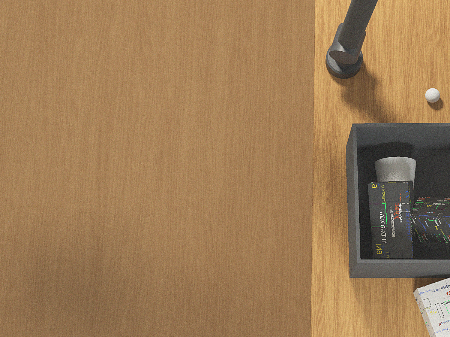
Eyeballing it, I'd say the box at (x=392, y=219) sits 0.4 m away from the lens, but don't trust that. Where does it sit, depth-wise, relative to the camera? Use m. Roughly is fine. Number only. 2.1
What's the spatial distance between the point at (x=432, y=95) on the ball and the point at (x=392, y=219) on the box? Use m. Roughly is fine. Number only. 0.3
